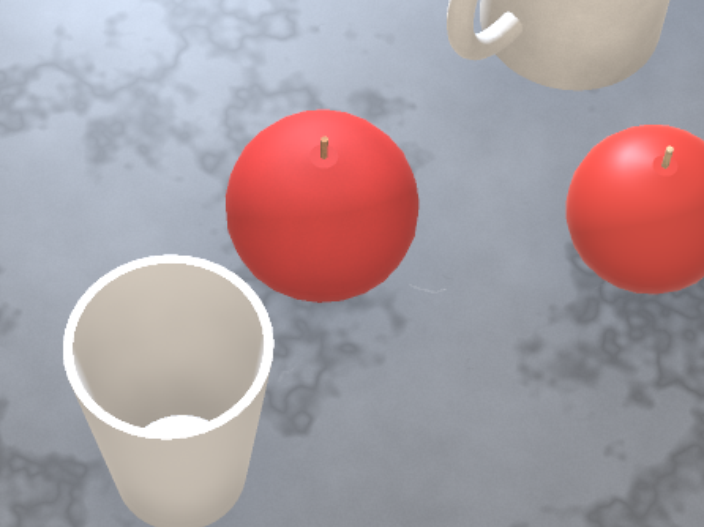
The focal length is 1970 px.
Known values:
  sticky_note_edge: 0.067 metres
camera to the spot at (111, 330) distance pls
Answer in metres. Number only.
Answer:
0.64
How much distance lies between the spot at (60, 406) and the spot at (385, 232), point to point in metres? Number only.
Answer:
0.132
